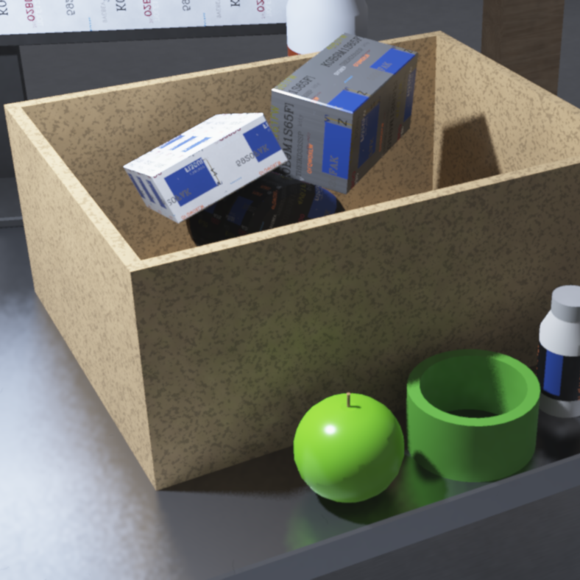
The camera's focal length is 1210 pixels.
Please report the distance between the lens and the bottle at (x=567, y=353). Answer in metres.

0.87 metres

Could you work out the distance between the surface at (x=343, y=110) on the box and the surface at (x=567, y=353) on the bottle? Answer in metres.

0.247 metres

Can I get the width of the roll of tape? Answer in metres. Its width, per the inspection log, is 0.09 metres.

0.09 metres

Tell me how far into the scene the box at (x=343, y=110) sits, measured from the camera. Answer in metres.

0.906 metres

